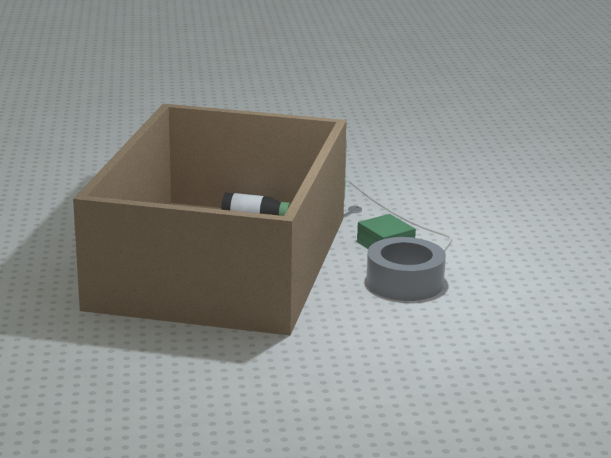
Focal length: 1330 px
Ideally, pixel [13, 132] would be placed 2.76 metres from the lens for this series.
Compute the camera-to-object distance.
2.49 metres.

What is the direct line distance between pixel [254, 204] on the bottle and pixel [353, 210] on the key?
0.18 metres.

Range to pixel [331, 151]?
1.99 metres.

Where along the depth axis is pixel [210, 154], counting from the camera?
2.15 metres.

